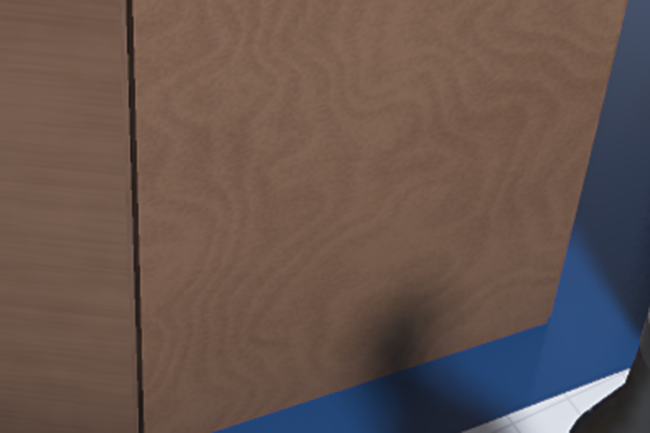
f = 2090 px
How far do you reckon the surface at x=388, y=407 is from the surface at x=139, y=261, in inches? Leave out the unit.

7.2

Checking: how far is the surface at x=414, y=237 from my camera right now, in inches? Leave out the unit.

34.9

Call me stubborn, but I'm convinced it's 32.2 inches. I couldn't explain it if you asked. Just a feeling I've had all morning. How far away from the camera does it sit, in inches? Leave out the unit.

34.9

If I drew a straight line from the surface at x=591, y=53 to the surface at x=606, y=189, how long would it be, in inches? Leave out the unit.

8.4

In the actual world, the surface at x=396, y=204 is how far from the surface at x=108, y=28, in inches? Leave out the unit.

8

